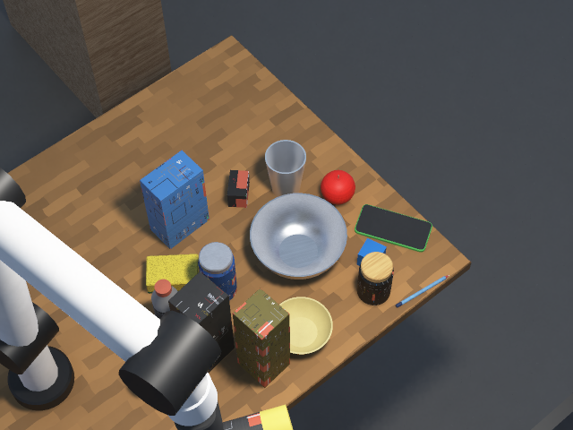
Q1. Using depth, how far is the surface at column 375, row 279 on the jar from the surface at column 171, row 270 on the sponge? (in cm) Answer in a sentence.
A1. A string stretched from the surface at column 375, row 279 on the jar to the surface at column 171, row 270 on the sponge would measure 39 cm.

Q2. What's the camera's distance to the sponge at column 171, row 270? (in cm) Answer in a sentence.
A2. The sponge at column 171, row 270 sits 203 cm from the camera.

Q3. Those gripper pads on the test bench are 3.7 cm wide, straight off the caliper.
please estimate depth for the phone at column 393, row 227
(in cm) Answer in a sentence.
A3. The scene depth at the phone at column 393, row 227 is 211 cm.

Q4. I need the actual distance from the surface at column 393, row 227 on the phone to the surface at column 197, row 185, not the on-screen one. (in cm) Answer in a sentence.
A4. The surface at column 393, row 227 on the phone and the surface at column 197, row 185 are 40 cm apart.

